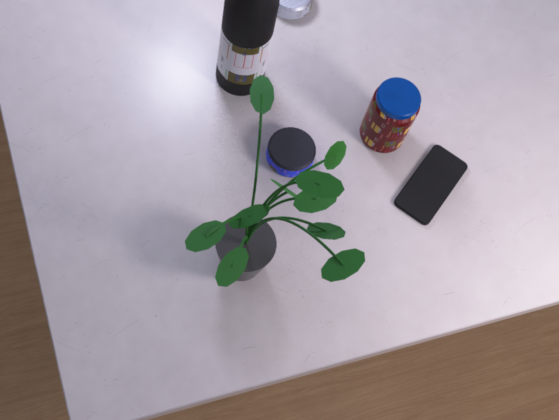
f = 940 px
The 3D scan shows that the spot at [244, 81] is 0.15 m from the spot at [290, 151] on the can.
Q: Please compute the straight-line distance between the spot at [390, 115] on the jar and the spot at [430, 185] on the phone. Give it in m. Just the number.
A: 0.17
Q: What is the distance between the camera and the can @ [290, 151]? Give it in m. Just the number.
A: 1.6
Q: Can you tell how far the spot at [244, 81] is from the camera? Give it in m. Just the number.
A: 1.63
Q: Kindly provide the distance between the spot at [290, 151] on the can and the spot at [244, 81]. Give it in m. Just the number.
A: 0.15
